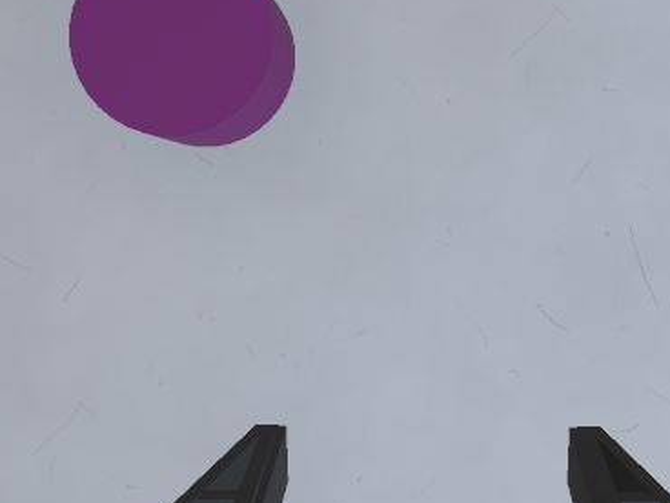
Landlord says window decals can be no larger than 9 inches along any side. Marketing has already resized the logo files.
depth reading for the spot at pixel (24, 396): 12 inches
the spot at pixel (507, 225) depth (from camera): 12 inches
